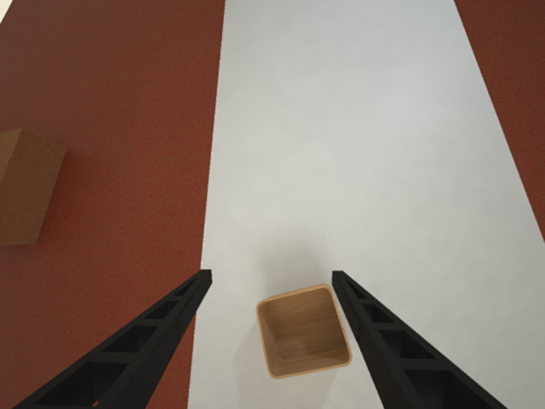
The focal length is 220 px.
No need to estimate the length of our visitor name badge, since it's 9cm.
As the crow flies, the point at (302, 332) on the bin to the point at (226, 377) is 14cm.
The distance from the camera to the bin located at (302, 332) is 32cm.
